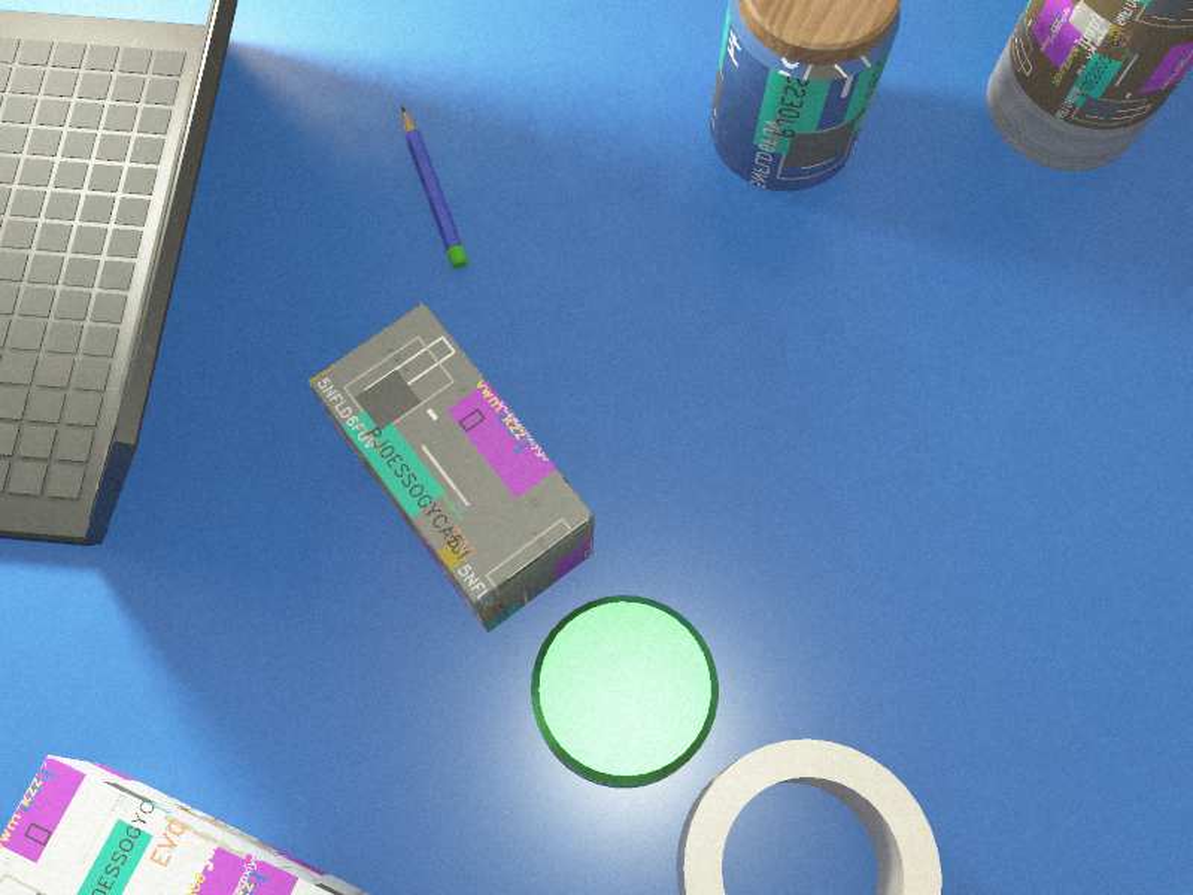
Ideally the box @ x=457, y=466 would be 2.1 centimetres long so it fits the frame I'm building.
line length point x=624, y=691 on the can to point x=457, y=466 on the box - 12.5 centimetres
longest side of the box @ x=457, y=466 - 14.2 centimetres
